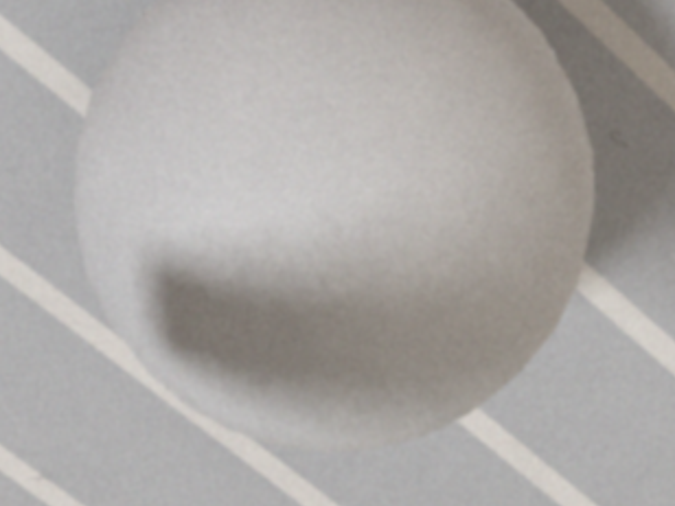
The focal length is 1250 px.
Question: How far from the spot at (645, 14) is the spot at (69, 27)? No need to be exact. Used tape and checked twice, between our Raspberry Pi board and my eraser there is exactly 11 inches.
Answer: 3 inches

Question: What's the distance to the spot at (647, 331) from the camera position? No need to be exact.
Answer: 8 inches

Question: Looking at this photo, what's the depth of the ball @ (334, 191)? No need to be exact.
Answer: 5 inches

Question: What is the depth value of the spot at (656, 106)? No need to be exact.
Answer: 8 inches

